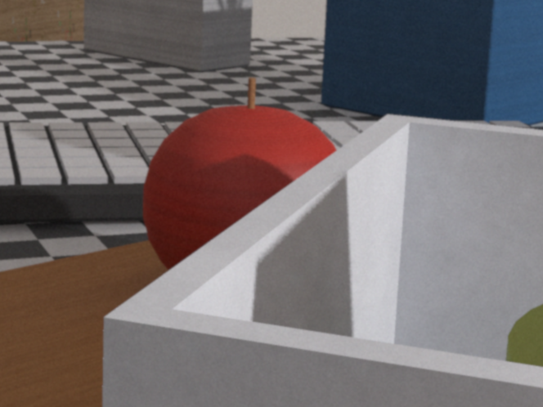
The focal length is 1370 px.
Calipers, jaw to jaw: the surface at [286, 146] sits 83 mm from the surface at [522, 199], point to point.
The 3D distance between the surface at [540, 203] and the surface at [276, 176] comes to 86 mm.
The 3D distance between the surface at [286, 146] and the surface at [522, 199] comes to 83 mm.
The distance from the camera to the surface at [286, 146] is 440 mm.
